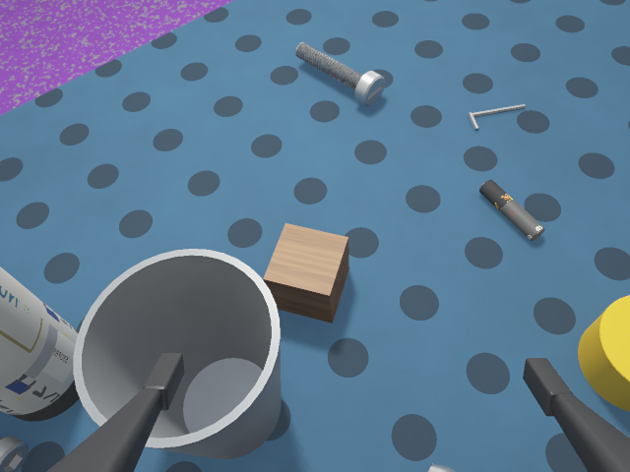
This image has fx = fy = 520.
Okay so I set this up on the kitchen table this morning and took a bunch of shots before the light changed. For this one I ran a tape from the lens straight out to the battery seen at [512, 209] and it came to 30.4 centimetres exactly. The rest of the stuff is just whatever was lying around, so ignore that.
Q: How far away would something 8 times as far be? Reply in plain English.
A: Going by the figure you gave, it's 243.2 centimetres.
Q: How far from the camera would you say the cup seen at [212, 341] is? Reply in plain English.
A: The cup seen at [212, 341] sits 25.8 centimetres from the camera.
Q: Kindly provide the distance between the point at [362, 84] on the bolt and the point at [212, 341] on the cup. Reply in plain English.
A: From the point at [362, 84] on the bolt to the point at [212, 341] on the cup it is 20.2 centimetres.
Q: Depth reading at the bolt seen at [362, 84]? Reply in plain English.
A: The bolt seen at [362, 84] has a depth from the camera of 35.4 centimetres.
